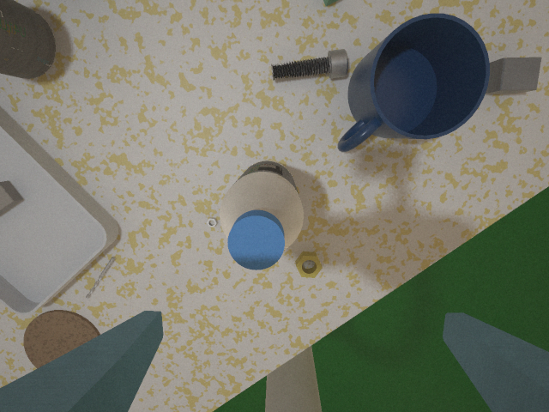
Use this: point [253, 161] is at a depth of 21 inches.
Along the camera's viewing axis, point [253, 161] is 21 inches out.
